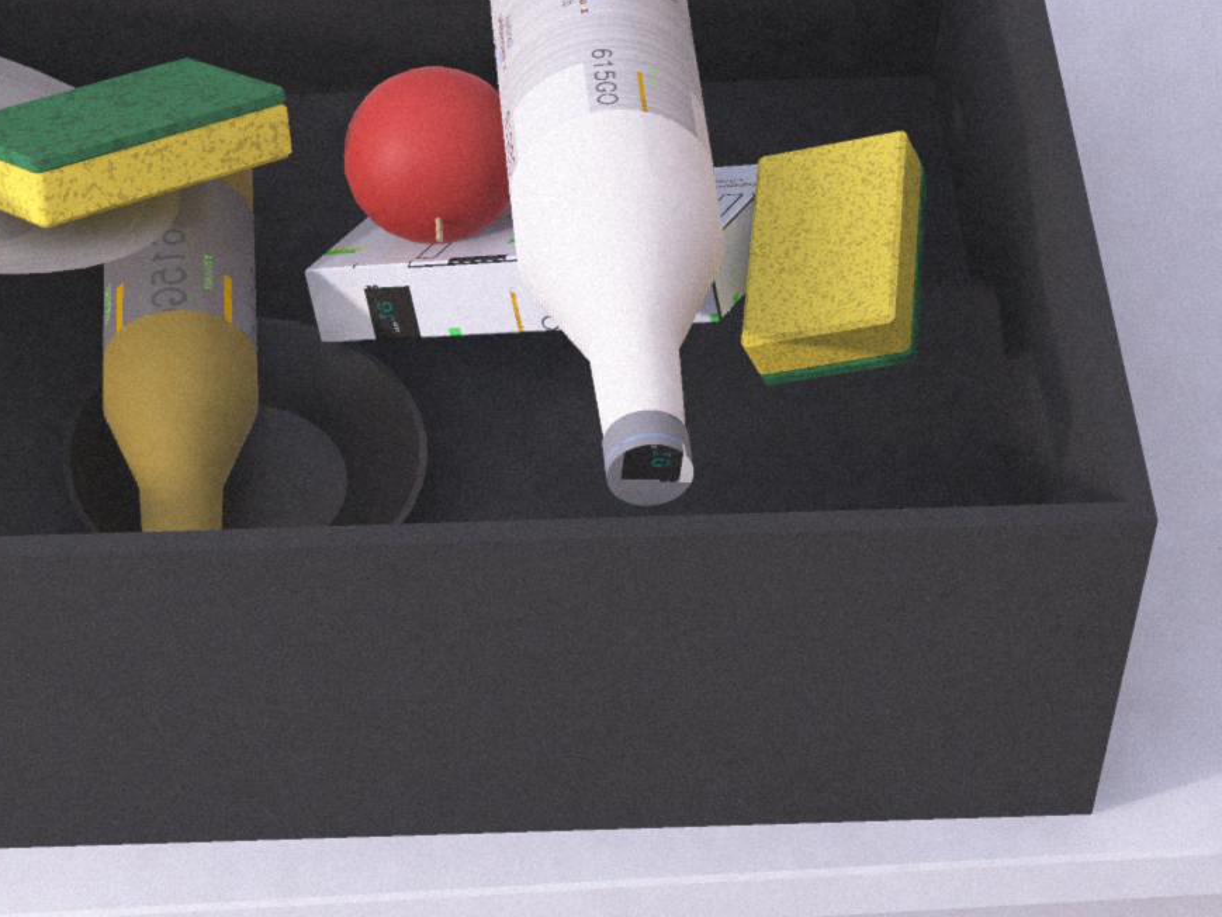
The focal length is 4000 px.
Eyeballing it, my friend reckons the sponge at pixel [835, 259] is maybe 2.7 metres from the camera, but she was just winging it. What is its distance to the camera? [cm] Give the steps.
Real size ≈ 6.5 cm
Opposite edges: (749, 252), (922, 263)
Apparent size = √((922 − 749)² + (263 − 252)²) = 173 px
Distance = focal length × real size / apparent size = 4000 × 6.5 / 173 = 150.3 cm
